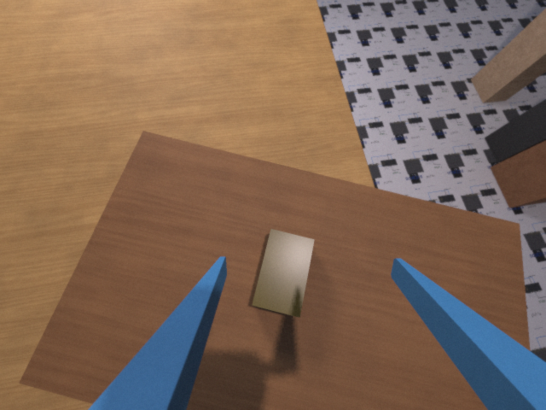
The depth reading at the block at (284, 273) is 291mm.
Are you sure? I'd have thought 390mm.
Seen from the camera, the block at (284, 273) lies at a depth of 291mm.
